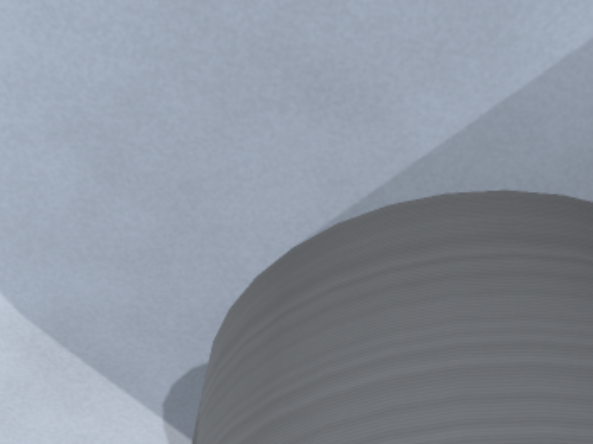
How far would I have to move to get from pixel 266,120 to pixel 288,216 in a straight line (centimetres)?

Straight line: 1.6 centimetres.

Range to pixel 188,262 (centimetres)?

Roughly 13.3 centimetres.

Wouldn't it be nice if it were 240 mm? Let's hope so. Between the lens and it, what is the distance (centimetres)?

Close to 13.3 centimetres.

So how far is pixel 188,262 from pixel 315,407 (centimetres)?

4 centimetres or so.

